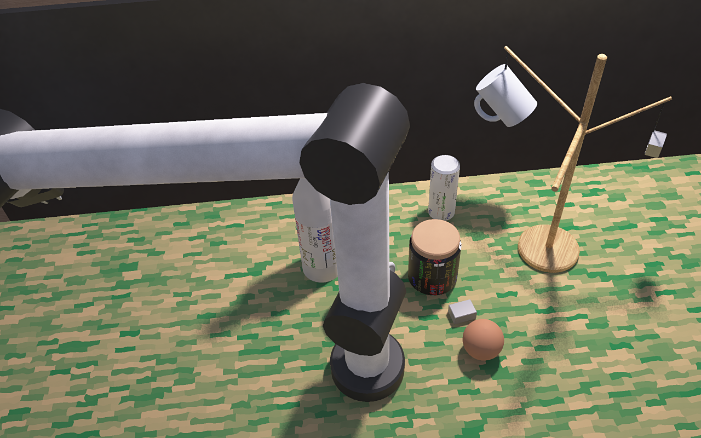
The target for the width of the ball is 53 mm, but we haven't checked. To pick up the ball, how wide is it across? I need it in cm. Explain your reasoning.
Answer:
Distance ≈ 104.3 cm
Endpoints: (468, 324), (498, 354)
Apparent span = √((498 - 468)² + (354 - 324)²) = 42 px
Focal length ≈ 650 px
True span = distance × apparent span / focal length = 104.3 × 42 / 650 = 6.7 cm
